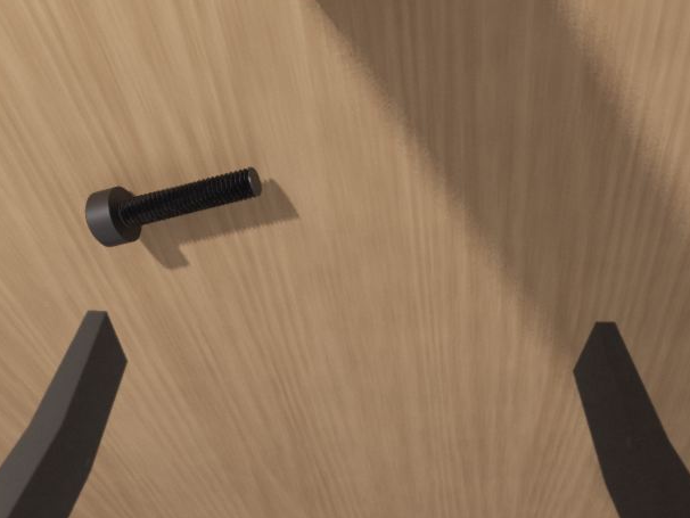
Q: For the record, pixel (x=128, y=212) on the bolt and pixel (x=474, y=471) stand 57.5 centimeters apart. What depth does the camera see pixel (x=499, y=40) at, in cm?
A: about 41.1 centimeters
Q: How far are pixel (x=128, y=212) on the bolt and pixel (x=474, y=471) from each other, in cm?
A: 57.5 centimeters
